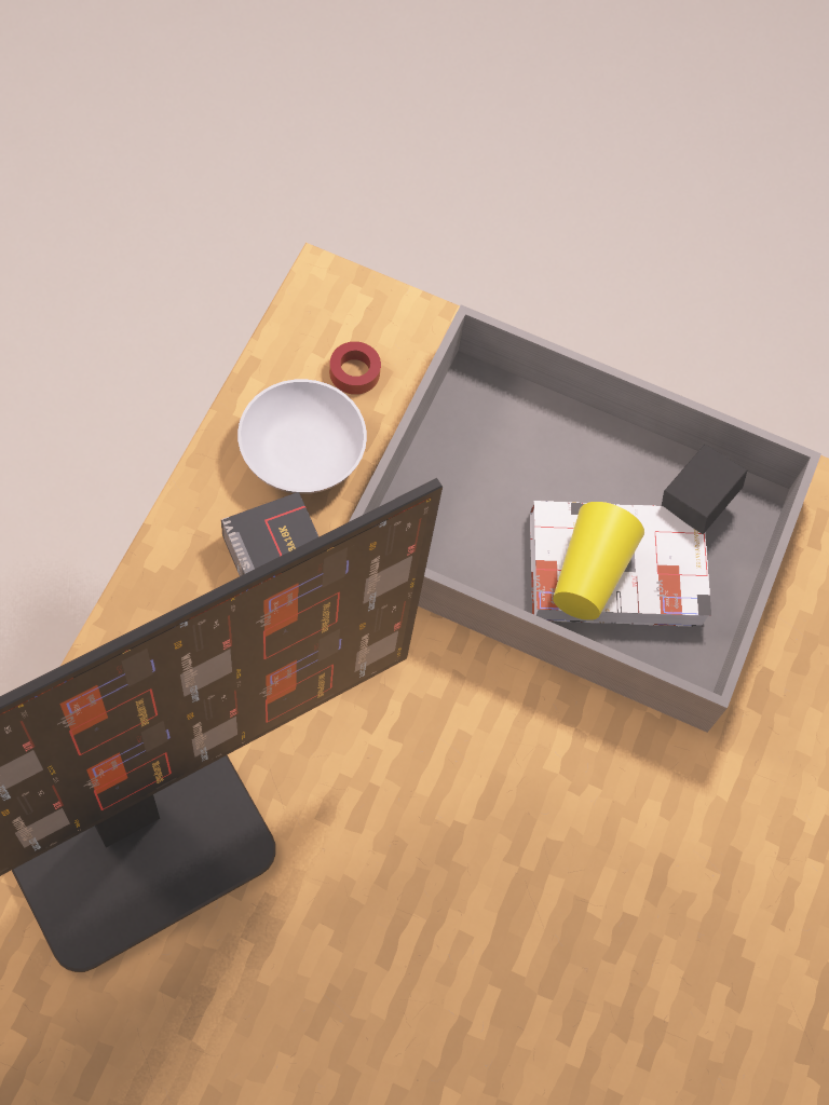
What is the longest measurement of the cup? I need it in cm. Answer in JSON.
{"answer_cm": 11}

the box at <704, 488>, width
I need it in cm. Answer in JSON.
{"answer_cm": 8}

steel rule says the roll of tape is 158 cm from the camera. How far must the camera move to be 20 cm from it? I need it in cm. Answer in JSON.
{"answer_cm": 138}

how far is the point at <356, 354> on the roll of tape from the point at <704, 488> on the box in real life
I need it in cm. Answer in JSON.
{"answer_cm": 38}

